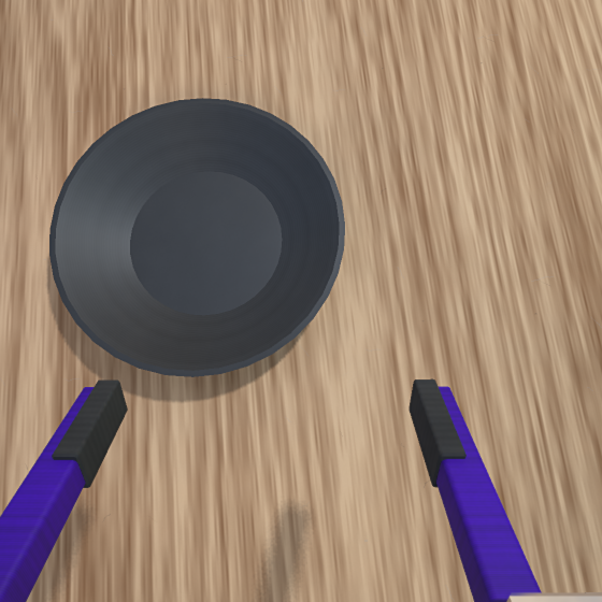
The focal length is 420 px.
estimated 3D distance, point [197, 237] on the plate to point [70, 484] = 15.6 centimetres
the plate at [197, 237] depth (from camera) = 23.3 centimetres
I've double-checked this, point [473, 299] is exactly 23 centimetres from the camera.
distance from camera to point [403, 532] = 20.5 centimetres
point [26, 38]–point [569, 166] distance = 34 centimetres
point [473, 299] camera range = 23 centimetres
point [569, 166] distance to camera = 24.7 centimetres
